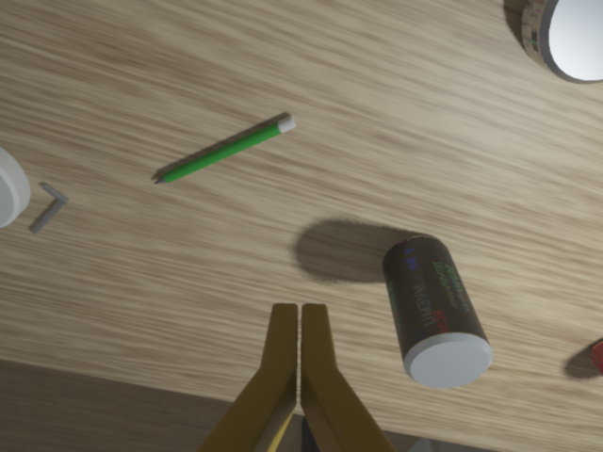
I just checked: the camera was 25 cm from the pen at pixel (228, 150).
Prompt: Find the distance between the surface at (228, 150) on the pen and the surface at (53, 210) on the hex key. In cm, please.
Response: About 13.5 cm

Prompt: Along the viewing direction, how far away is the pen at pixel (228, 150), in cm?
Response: 25 cm

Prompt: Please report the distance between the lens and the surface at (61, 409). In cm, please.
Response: About 159 cm

